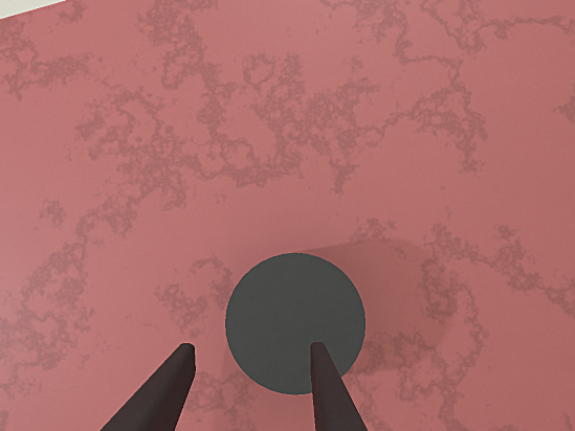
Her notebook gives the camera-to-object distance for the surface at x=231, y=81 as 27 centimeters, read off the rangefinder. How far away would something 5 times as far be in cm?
135
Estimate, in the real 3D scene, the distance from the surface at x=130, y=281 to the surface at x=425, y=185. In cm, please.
18.5
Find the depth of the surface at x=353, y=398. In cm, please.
25.4
